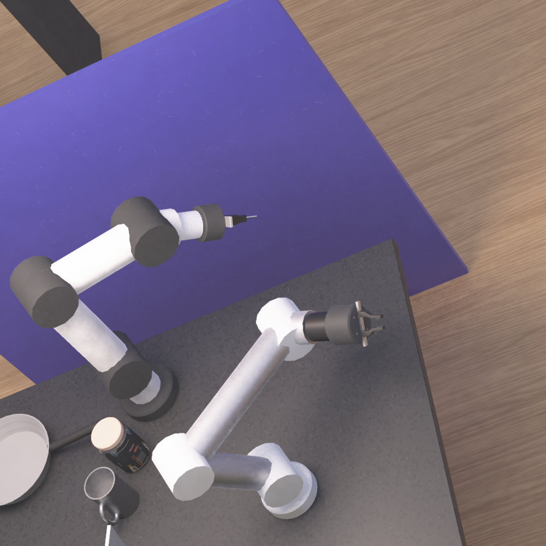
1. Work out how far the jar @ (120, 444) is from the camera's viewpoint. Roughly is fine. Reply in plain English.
The depth of the jar @ (120, 444) is 385 cm.
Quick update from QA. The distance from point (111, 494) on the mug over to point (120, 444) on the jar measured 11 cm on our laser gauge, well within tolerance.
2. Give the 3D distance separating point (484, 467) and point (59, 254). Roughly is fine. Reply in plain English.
As the crow flies, point (484, 467) to point (59, 254) is 112 cm.
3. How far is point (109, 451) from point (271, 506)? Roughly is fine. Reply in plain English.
Measured point to point, point (109, 451) and point (271, 506) are 42 cm apart.
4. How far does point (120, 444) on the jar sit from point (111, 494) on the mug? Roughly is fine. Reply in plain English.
The vector from point (111, 494) on the mug to point (120, 444) on the jar has a length of 11 cm.
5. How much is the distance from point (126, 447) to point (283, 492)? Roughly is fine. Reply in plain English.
Going straight from point (126, 447) to point (283, 492) covers 41 cm.
